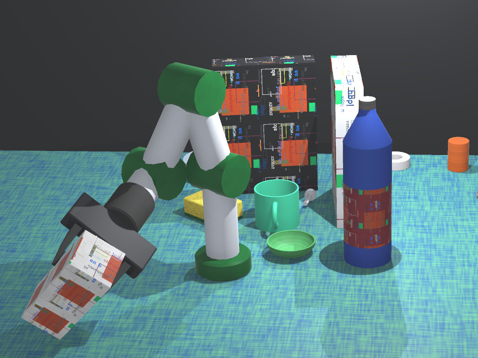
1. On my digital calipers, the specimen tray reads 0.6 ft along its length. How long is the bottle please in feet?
1
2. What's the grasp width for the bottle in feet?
0.3
